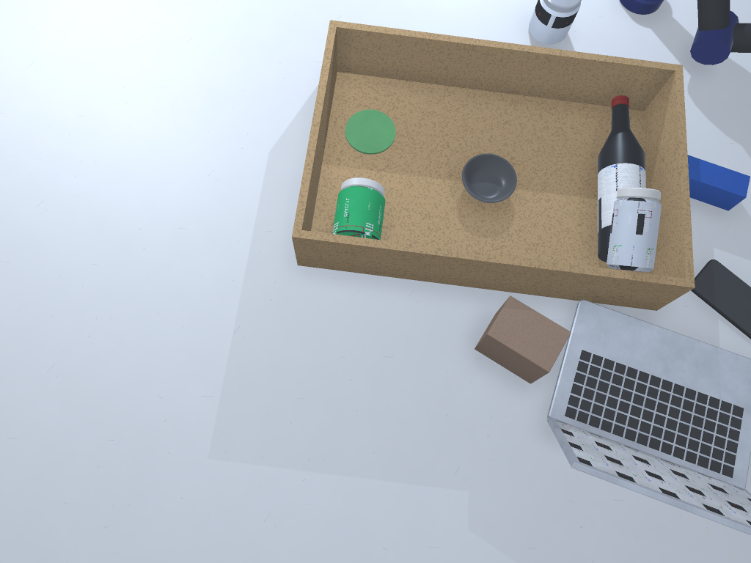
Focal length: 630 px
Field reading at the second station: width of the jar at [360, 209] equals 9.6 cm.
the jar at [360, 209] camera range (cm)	124.2
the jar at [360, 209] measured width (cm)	9.6
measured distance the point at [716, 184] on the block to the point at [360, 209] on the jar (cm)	76.7
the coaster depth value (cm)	141
